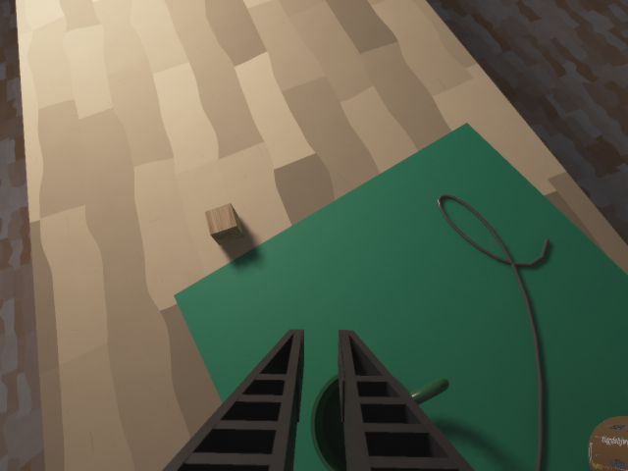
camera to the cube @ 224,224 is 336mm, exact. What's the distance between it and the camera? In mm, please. 336mm
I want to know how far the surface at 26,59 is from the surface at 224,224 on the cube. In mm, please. 389mm
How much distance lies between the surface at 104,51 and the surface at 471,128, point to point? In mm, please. 443mm
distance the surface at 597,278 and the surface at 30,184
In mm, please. 536mm
